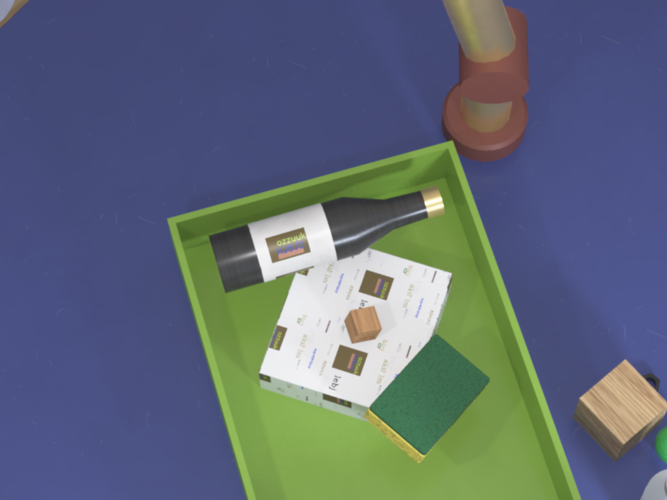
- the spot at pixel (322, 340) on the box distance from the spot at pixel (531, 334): 0.2m
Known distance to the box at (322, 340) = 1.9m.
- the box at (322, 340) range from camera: 1.9m
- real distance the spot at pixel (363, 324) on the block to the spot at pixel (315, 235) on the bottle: 0.1m
